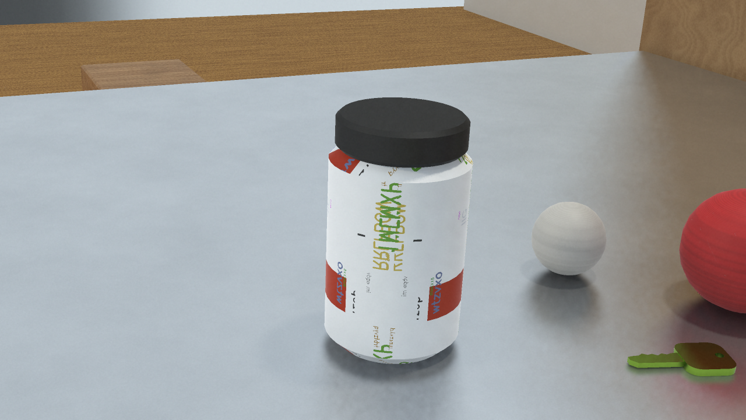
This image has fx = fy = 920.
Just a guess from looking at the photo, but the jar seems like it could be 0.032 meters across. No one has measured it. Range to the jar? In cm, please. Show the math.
Real size ≈ 6.0 cm
Edge pixels: (327, 226), (466, 234)
Apparent size = √((466 − 327)² + (234 − 226)²) = 139 px
Depth = focal length × real size ÷ apparent size = 920 × 6.0 ÷ 139 = 39.7 cm
